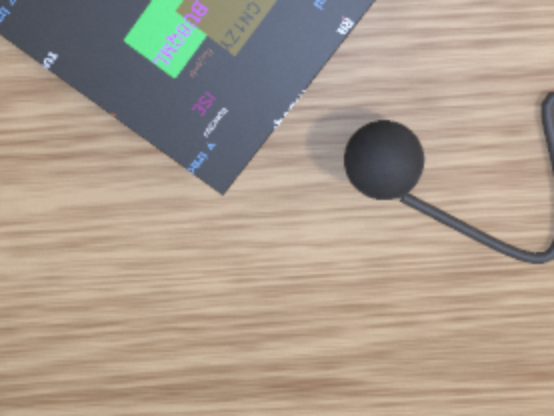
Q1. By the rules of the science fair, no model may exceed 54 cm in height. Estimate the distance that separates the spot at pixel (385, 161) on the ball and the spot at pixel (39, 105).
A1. That's roughly 19.4 cm.

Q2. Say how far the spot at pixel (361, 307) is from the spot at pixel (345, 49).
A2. They're about 15.3 cm apart.

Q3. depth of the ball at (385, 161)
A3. Close to 38.5 cm.

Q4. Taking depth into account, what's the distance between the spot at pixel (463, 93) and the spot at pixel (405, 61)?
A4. About 3.7 cm.

